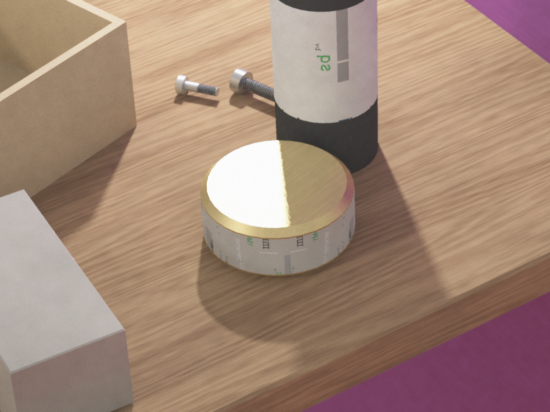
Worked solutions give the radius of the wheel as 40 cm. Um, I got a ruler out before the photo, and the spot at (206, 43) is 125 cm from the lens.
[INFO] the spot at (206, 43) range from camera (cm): 125
